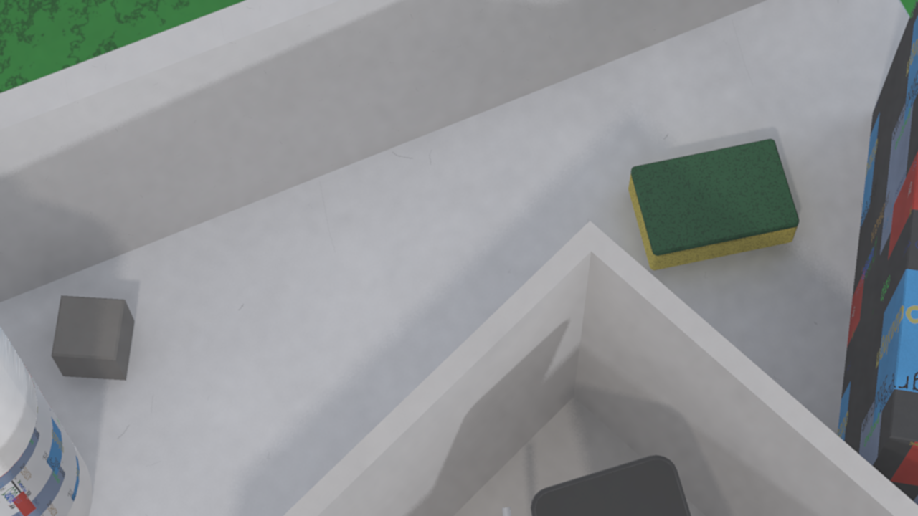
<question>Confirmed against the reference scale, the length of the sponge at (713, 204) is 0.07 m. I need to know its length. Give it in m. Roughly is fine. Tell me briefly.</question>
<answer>0.07 m, going by the figure you gave.</answer>
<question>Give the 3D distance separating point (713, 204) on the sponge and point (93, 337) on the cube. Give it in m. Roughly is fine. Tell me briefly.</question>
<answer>It comes to 0.28 m.</answer>
